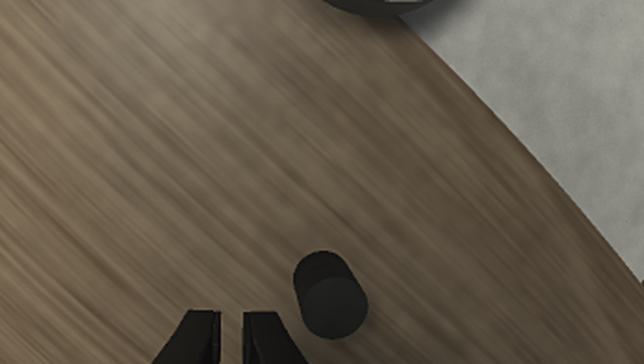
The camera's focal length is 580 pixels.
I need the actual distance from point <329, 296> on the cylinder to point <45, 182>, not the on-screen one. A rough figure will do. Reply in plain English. approx 6 inches
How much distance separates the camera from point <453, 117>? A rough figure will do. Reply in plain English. Point <453, 117> sits about 12 inches away.
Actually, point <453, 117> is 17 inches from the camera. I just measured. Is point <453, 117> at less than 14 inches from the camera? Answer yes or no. no
